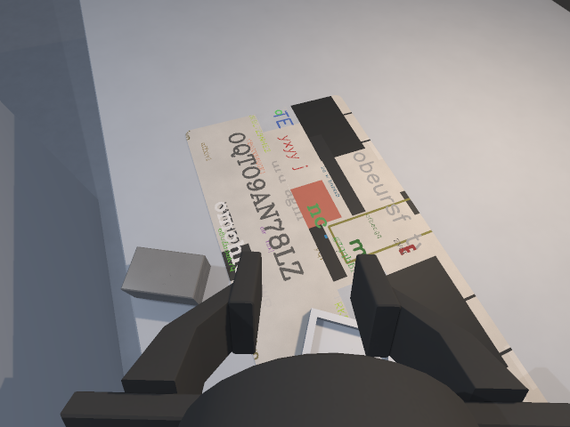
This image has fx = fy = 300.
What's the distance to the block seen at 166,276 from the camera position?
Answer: 28.9 centimetres.
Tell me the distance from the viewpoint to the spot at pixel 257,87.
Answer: 47.7 centimetres.
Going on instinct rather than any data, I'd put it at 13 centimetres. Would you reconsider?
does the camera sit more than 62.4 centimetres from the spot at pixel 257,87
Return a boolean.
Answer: False
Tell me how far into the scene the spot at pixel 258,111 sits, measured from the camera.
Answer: 45.1 centimetres.
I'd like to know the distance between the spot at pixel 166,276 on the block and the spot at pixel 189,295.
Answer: 3.1 centimetres.
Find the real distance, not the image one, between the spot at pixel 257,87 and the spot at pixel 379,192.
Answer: 25.8 centimetres.
